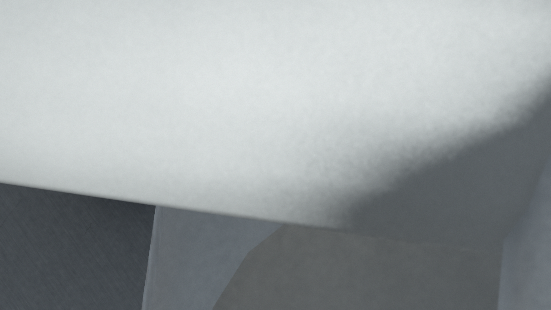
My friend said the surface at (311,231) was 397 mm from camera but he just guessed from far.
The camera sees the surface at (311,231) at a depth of 528 mm.
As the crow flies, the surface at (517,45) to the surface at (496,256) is 77 mm.
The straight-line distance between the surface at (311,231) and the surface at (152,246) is 119 mm.
